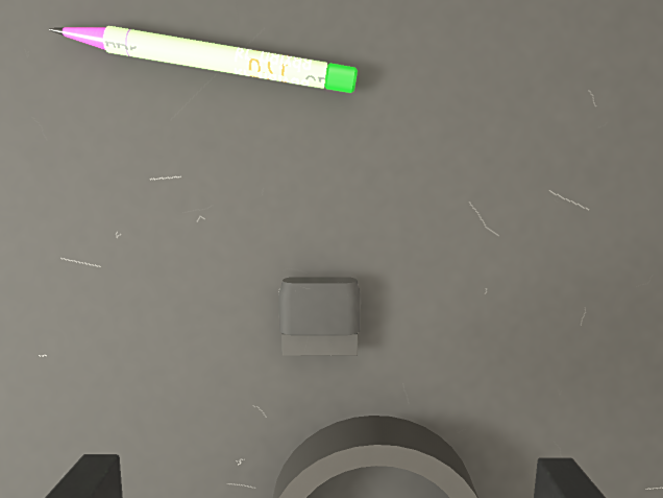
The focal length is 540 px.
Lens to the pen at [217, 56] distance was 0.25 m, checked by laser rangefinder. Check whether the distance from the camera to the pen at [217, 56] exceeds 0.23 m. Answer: yes
